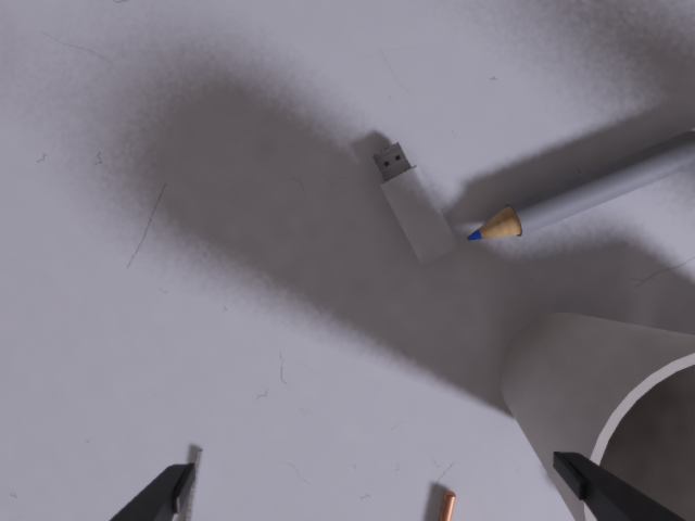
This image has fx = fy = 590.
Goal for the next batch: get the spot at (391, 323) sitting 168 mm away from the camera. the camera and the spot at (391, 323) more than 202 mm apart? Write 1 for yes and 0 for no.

1

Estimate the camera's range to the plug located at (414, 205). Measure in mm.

About 247 mm.

